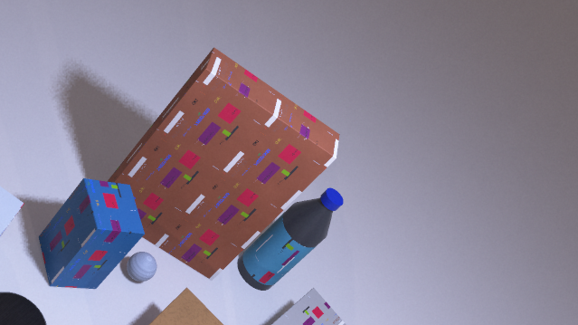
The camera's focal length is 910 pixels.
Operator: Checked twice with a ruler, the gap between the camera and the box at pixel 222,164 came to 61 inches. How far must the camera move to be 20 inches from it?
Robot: 41 inches
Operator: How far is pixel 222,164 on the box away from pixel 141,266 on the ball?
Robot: 9 inches
